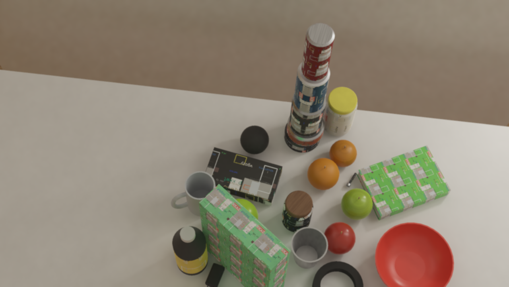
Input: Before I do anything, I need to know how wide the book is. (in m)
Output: 0.17 m
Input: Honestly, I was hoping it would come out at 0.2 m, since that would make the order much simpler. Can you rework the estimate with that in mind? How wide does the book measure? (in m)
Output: 0.17 m
